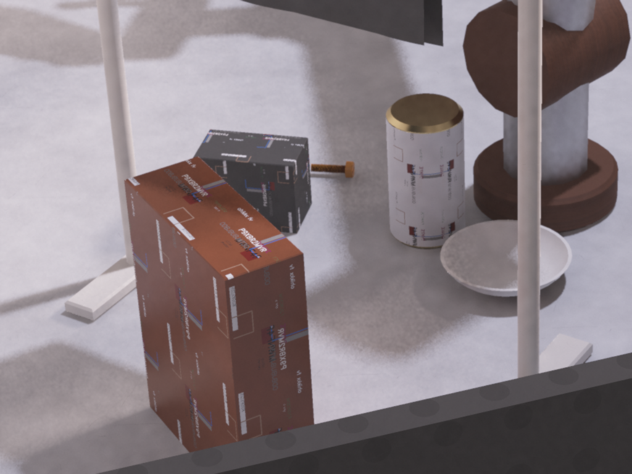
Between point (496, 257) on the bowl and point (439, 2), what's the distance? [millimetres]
Estimated: 352 mm.
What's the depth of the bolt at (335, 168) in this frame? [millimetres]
1932 mm, roughly.
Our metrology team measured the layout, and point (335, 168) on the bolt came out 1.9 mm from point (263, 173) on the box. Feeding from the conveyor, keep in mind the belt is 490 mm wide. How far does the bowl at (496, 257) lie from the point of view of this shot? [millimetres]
Depth: 1803 mm.
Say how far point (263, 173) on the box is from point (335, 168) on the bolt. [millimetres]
About 118 mm, going by the photo. Is 1.9 mm a typo?
